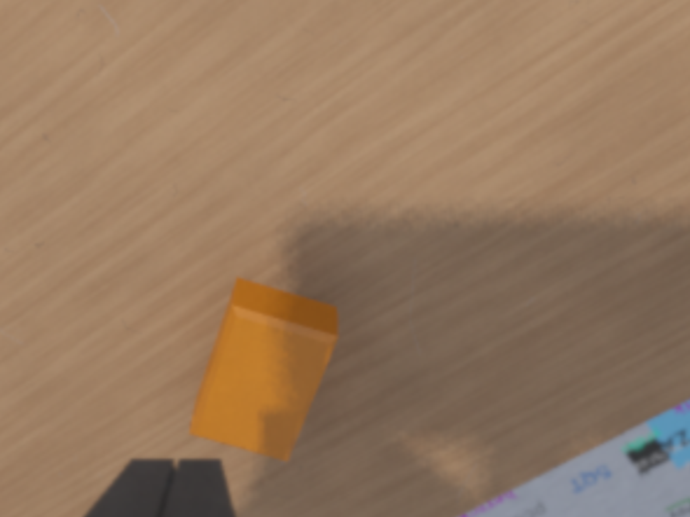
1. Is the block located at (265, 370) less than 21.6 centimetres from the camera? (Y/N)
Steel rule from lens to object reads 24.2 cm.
N
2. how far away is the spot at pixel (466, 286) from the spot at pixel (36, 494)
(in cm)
I get 14.4 centimetres.
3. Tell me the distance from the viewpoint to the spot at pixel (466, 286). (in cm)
That's 25.4 centimetres.
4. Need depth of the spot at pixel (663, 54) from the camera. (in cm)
The camera is 22.9 centimetres from the spot at pixel (663, 54).
